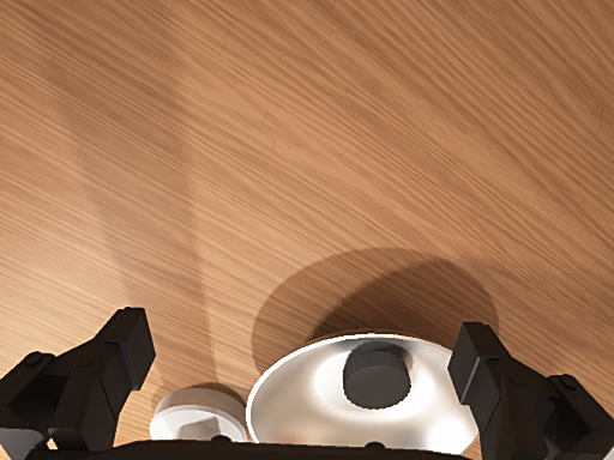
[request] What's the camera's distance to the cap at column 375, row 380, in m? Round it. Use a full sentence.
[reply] The distance from the camera to the cap at column 375, row 380 is 0.31 meters.
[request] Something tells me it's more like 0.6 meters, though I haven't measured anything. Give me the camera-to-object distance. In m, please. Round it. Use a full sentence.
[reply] Measured from the camera, the cap at column 375, row 380 is 0.31 meters away.
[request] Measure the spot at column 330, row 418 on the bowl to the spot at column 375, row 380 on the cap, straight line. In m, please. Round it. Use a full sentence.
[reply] As the crow flies, the spot at column 330, row 418 on the bowl to the spot at column 375, row 380 on the cap is 0.08 meters.
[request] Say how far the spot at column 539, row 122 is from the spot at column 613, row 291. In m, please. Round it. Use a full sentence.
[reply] The segment joining the spot at column 539, row 122 and the spot at column 613, row 291 has a length of 0.16 meters.
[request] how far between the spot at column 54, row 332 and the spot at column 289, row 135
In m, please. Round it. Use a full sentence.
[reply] As the crow flies, the spot at column 54, row 332 to the spot at column 289, row 135 is 0.26 meters.
